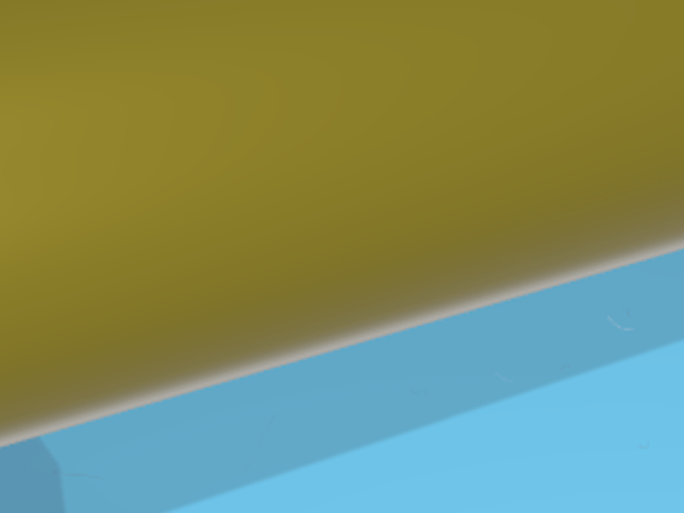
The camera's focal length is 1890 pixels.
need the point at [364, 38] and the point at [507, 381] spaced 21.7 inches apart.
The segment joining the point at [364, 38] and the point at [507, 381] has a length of 13.4 inches.
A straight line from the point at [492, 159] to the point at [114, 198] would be 1.4 inches long.
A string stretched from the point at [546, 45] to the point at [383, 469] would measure 12.8 inches.
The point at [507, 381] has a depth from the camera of 19.3 inches.
